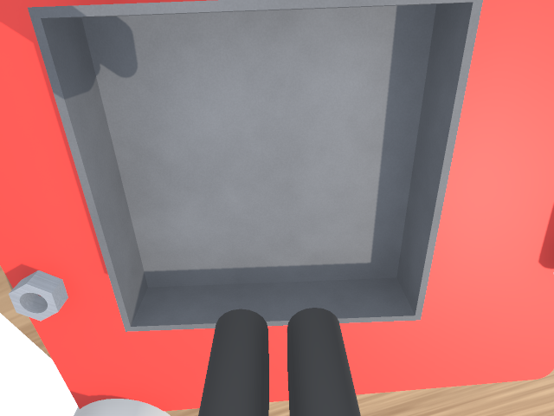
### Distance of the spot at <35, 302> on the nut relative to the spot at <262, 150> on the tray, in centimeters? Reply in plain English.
About 17.7 cm.

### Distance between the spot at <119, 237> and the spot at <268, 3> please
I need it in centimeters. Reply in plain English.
I get 13.5 cm.

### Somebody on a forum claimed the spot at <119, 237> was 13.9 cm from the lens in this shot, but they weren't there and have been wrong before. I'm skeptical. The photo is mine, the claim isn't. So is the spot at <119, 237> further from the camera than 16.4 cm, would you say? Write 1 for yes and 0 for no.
1

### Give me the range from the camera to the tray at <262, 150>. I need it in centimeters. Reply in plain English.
Estimated at 19.6 cm.

